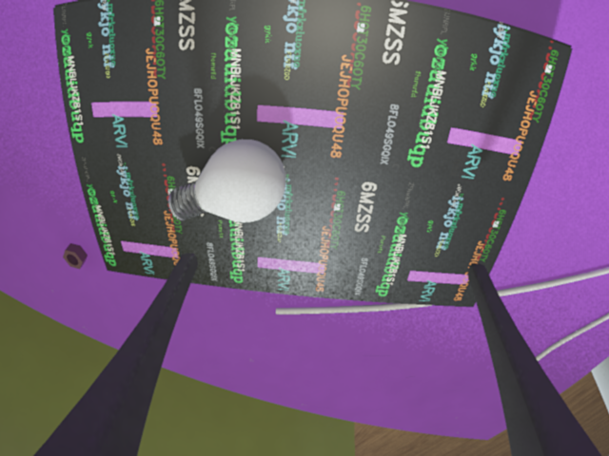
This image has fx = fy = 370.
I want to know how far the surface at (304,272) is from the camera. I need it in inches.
6.3 inches.
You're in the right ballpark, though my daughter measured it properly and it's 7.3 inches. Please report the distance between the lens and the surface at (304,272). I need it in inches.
7.3 inches.
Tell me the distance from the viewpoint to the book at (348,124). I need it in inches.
5.5 inches.
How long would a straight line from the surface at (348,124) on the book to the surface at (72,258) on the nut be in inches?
8 inches.
